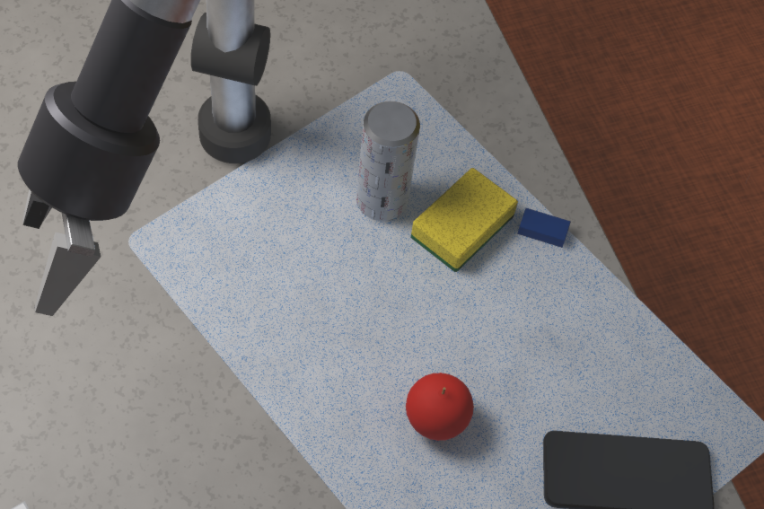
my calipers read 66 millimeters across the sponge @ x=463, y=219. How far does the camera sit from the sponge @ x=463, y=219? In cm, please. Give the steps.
Real size = 6.6 cm (as stated)
Edge pixels: (441, 195), (487, 242)
Apparent size = sqrt((487 - 441)^2 + (242 - 195)^2) = 66 px
Focal length ≈ 1270 px
Depth = focal length * real size / apparent size = 1270 * 6.6 / 66 = 127.0 cm
